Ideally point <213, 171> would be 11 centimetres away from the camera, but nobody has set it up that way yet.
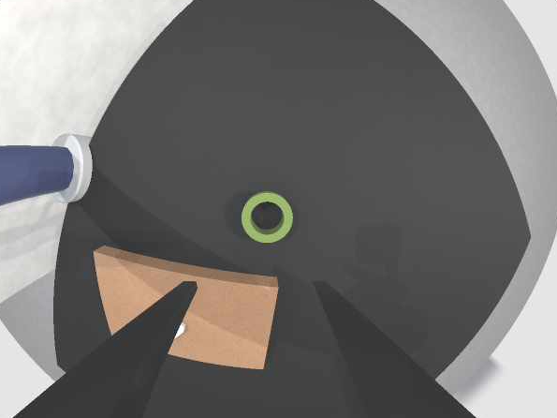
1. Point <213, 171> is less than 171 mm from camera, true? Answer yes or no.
No
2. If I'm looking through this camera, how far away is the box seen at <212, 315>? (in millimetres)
214 mm
